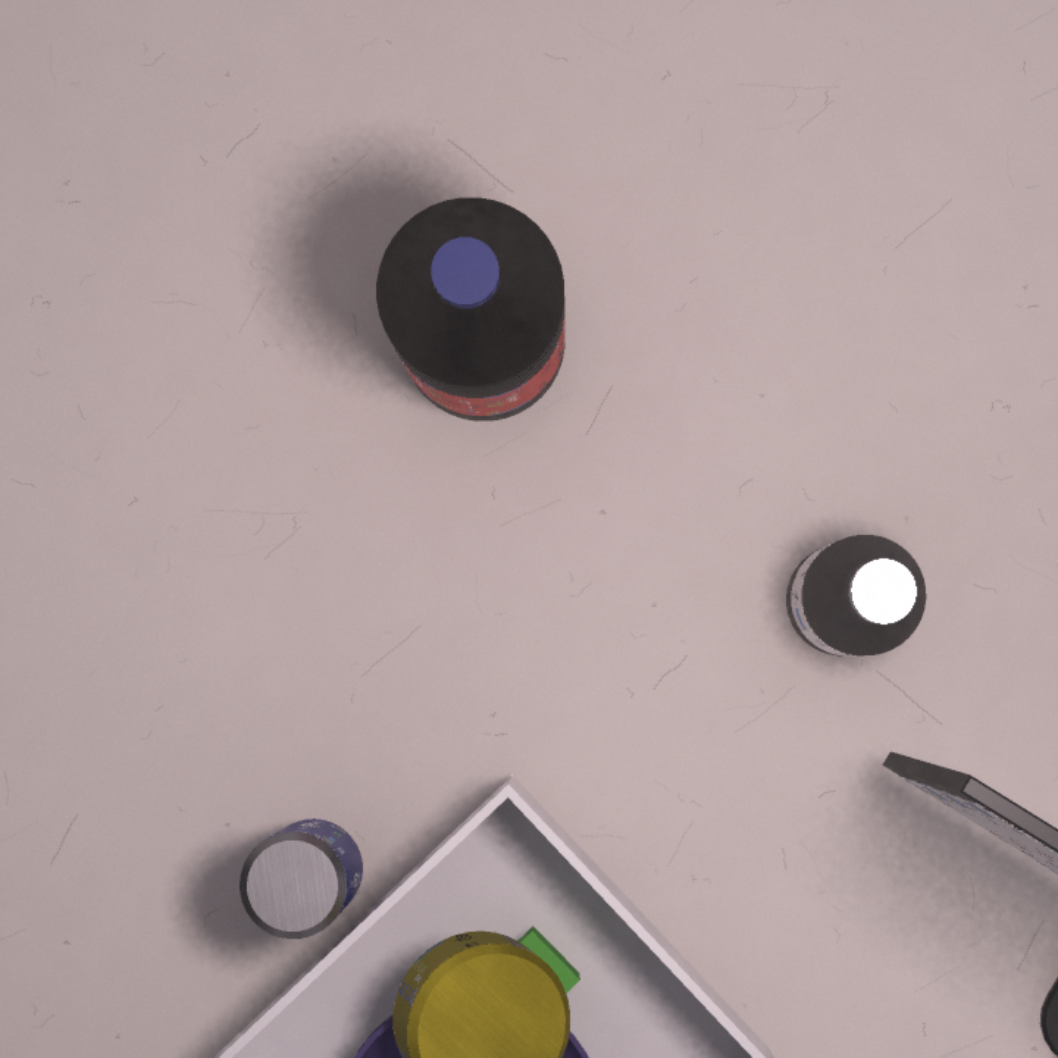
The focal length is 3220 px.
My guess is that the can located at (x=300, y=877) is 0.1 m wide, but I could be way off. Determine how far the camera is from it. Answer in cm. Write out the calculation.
Real span ≈ 5.1 cm
Endpoints: (264, 841), (338, 914)
Apparent span = √((338 − 264)² + (914 − 841)²) = 104 px
Distance from the camera = focal length × real span ÷ apparent span = 3220 × 5.1 ÷ 104 = 157.9 cm
